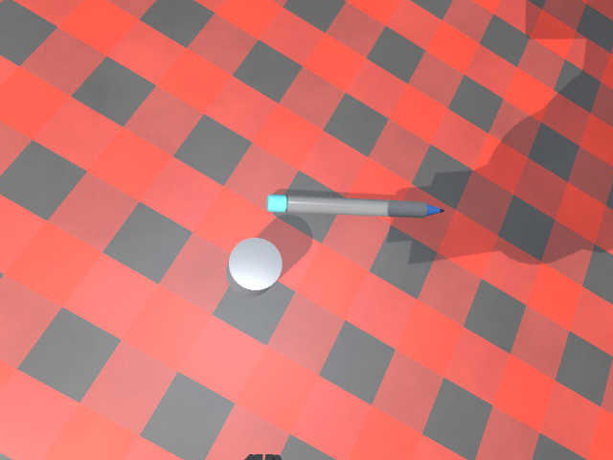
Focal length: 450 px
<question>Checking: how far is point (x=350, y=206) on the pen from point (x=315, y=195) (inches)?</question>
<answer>0.8</answer>
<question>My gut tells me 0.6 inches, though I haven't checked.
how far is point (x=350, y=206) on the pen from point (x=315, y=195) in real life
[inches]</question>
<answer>0.8</answer>
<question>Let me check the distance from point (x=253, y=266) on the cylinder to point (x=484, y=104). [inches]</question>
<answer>7.2</answer>
